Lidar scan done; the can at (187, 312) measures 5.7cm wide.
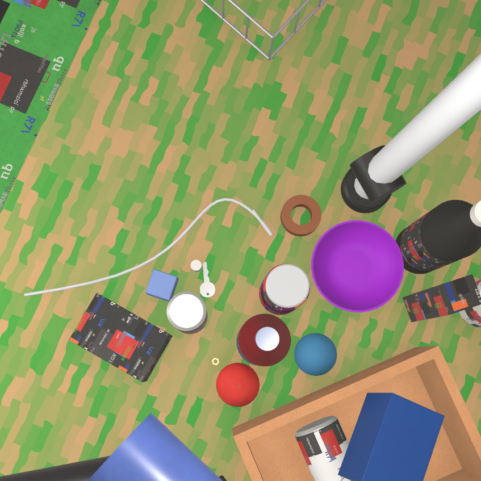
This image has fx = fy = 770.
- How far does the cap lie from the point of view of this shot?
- 113.7cm
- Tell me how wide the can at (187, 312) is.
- 5.7cm
